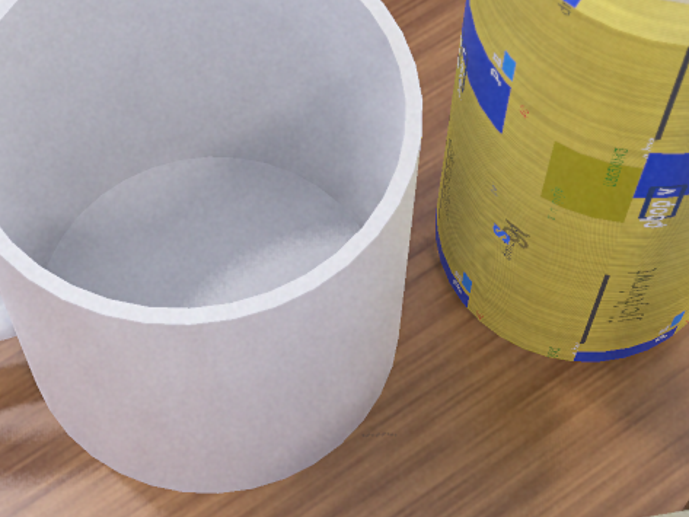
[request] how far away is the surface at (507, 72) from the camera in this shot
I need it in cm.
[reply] 28.7 cm.
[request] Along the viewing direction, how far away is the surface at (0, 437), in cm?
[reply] 36.3 cm from the camera.
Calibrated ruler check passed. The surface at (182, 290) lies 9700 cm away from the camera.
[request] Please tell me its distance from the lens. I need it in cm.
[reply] It looks closer to 37.5 cm, so I'd double-check that 9700 cm.
